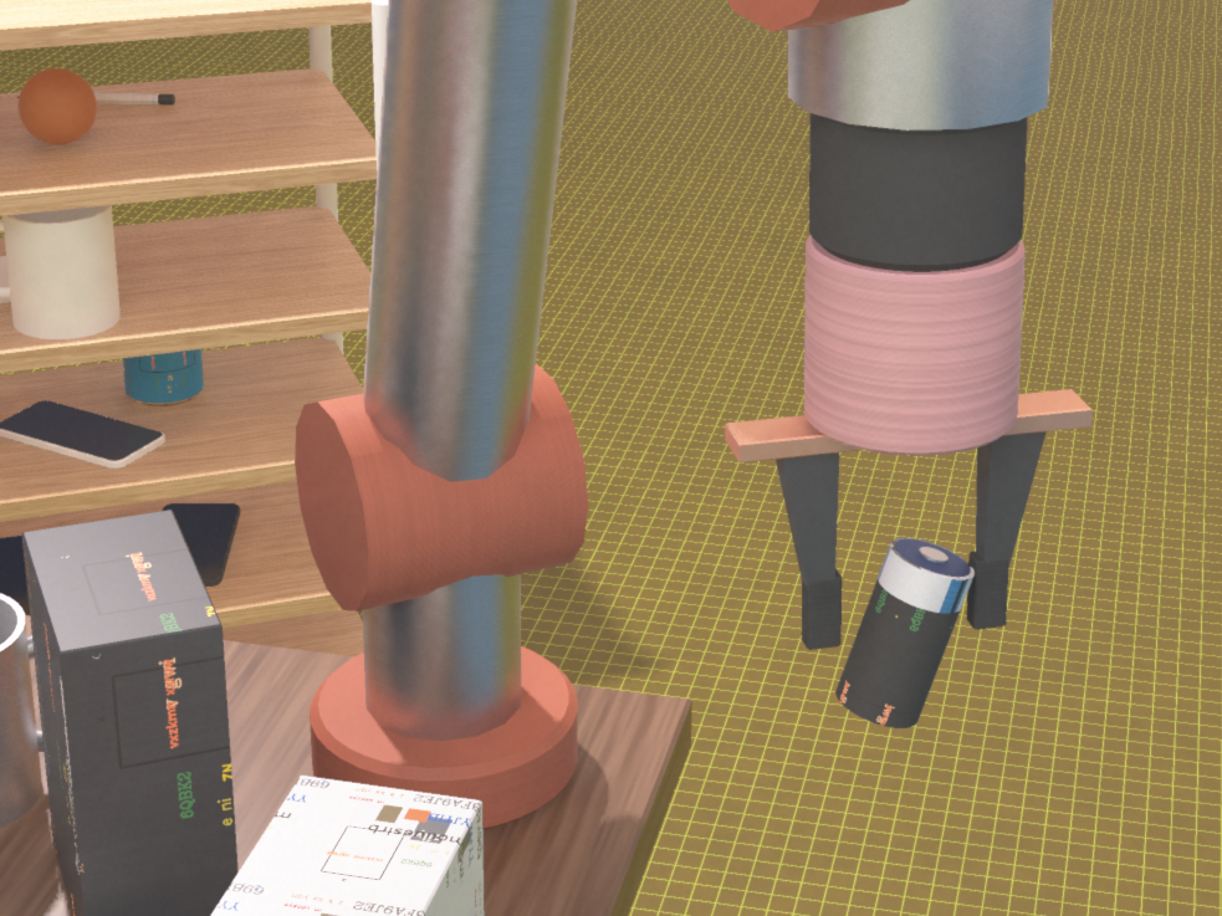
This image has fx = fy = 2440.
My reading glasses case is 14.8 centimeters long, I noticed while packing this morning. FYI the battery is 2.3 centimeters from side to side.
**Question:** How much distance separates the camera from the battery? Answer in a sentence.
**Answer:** Seen from the camera, the battery lies at a depth of 63.4 centimeters.

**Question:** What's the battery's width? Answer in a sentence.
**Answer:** The battery has a width of 2.3 centimeters.

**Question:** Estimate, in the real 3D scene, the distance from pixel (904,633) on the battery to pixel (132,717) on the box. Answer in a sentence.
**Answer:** A straight line from pixel (904,633) on the battery to pixel (132,717) on the box would be 32.8 centimeters long.

